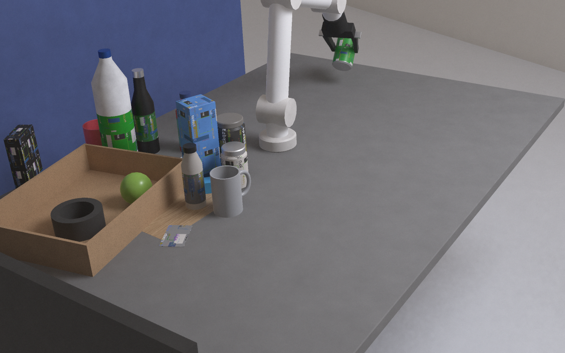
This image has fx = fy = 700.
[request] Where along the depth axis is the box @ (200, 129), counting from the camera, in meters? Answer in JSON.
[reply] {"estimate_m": 1.65}
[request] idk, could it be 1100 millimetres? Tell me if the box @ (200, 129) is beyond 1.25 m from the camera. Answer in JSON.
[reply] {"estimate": true}
